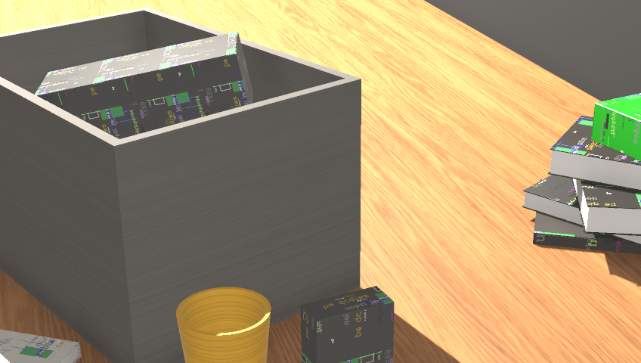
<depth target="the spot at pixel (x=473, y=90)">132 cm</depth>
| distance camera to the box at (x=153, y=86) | 78 cm |
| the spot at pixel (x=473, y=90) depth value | 132 cm |
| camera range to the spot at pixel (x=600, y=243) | 90 cm |
